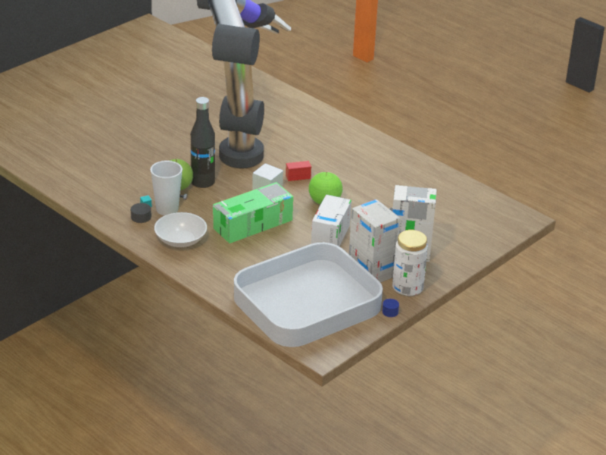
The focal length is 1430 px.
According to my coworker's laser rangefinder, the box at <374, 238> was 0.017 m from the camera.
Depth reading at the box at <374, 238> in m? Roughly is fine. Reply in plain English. About 3.1 m, going by the photo. Is 0.017 m a typo?
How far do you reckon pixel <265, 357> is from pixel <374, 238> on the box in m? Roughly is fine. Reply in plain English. Looks like 1.3 m.
